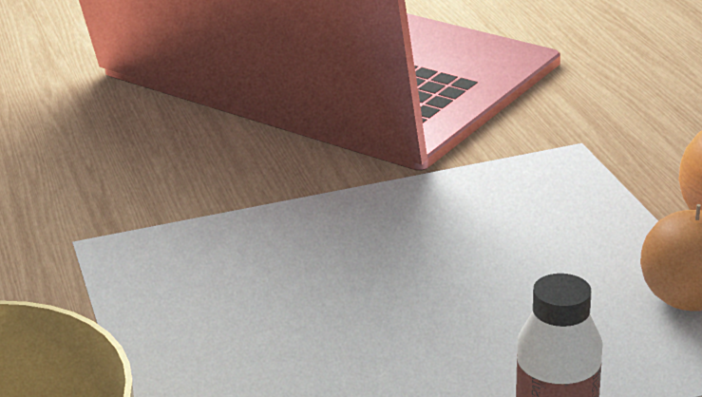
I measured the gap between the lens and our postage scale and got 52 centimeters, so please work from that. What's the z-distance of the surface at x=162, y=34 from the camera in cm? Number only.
117

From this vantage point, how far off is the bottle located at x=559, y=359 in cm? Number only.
76

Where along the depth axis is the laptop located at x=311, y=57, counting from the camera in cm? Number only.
108.3

